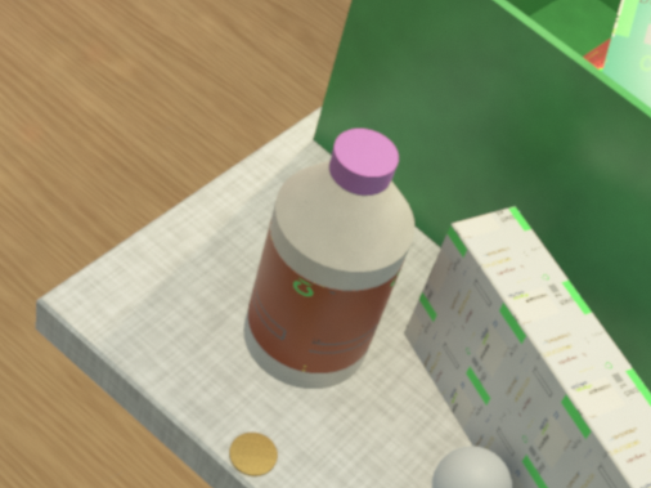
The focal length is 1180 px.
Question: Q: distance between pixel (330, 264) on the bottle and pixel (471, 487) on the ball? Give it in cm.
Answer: 12.8 centimeters

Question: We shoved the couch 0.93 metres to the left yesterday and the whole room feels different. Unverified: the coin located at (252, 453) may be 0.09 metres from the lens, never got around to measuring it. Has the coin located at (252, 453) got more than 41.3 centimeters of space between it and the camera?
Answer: yes

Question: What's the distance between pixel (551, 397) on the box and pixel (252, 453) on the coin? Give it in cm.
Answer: 15.2 centimeters

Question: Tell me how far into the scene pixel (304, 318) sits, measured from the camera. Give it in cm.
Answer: 58.1 centimeters

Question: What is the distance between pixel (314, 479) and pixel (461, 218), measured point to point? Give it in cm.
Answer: 18.2 centimeters

